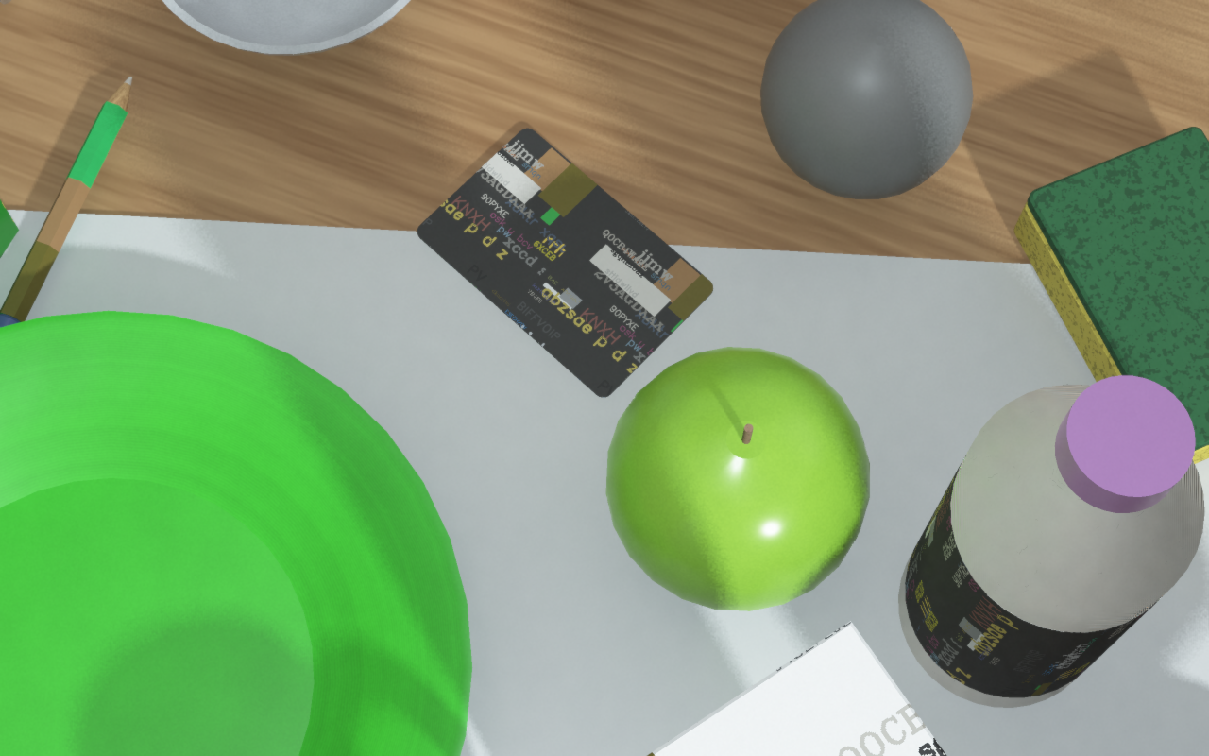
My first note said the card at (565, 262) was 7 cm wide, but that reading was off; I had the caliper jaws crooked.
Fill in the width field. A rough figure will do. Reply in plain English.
Roughly 5 cm.
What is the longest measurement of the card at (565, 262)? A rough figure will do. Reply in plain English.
9 cm, roughly.
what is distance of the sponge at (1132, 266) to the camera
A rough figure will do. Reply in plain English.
Its depth is about 64 cm.
